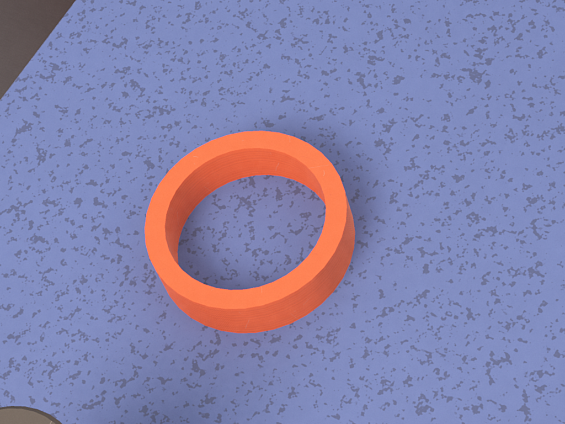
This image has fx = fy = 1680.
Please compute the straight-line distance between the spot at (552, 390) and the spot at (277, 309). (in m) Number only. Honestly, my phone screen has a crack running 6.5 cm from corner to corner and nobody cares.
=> 0.127
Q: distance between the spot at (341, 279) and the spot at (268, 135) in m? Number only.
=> 0.078
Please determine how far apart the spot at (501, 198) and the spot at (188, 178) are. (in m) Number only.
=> 0.147
